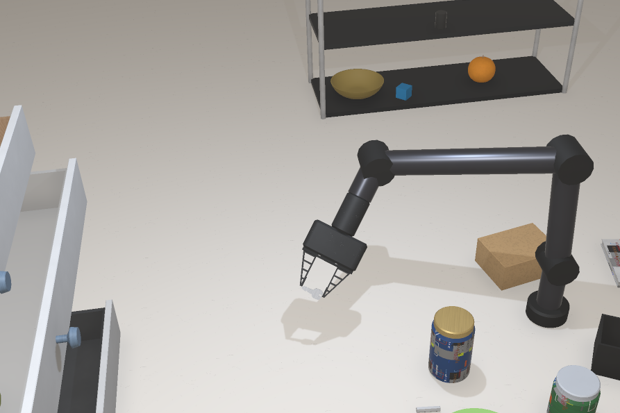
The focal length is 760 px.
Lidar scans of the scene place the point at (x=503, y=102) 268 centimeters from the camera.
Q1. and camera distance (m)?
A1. 2.68 metres

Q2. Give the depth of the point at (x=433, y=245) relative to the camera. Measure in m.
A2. 2.05 metres

